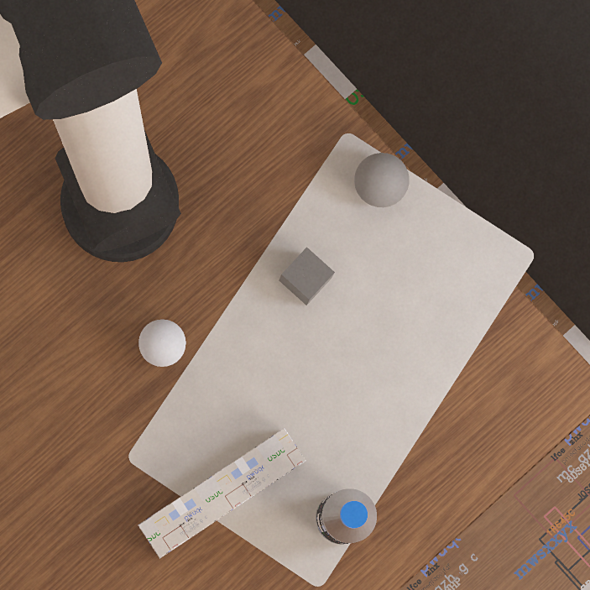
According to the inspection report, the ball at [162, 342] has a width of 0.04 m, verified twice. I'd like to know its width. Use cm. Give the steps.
True size = 4.0 cm, as given
No estimate is needed, so the answer is 4.0 cm.
